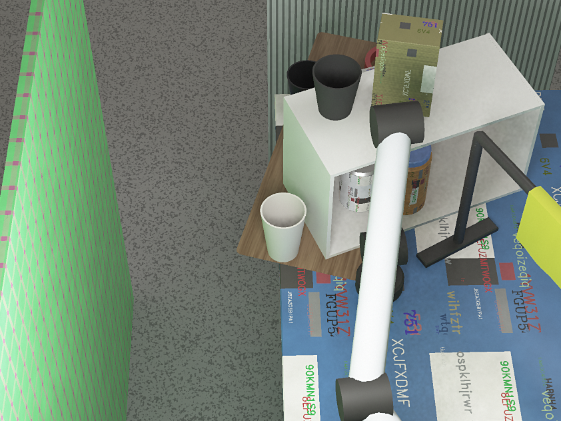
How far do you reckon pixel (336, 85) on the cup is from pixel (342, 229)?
28 cm.

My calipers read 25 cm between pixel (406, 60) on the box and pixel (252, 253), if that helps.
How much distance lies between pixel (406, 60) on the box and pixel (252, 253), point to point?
25 cm.

